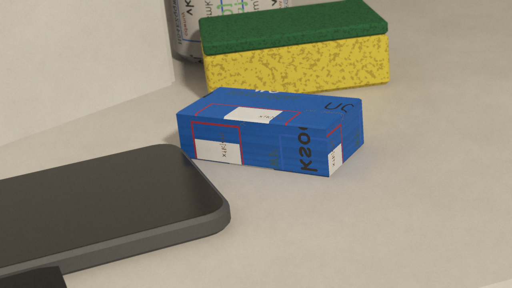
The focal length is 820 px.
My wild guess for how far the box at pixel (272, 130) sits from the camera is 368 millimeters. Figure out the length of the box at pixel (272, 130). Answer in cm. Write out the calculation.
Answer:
Distance ≈ 33.7 cm
Edges: (177, 123), (363, 139)
Size in pixels = √((363 - 177)² + (139 - 123)²) = 187 px
Actual size = distance · size in pixels / focal length = 33.7 · 187 / 820 = 7.7 cm
